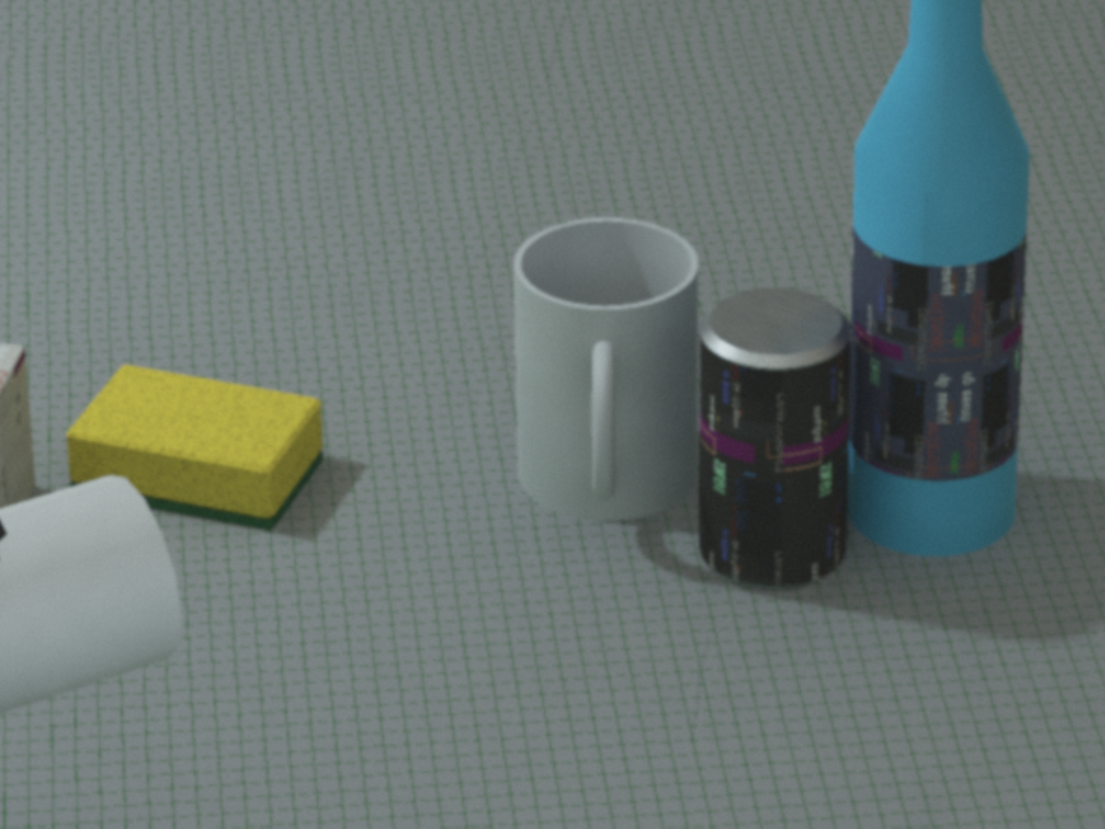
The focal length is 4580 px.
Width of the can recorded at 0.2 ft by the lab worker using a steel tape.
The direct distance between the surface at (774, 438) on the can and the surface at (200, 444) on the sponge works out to 0.8 ft.
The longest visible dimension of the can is 0.4 ft.
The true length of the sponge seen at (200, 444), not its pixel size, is 0.3 ft.
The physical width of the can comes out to 0.2 ft.
